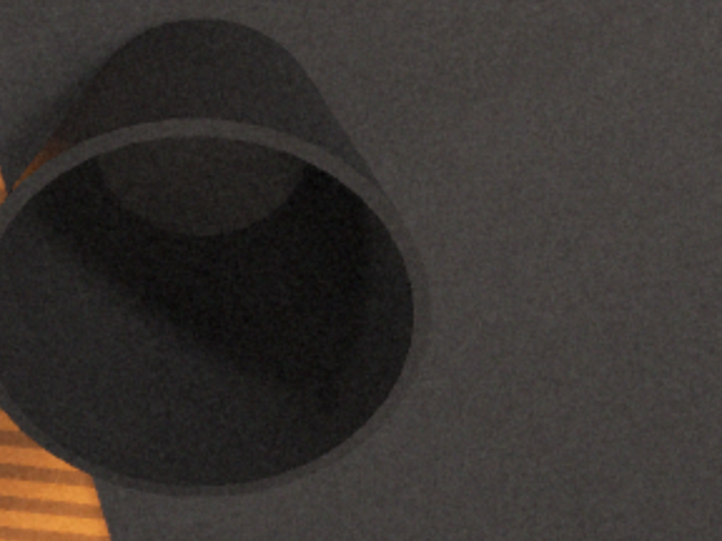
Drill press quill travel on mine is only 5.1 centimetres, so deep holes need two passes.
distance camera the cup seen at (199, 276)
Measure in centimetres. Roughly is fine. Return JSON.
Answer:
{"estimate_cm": 25}
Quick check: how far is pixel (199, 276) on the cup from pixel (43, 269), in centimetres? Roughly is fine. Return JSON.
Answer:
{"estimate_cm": 5}
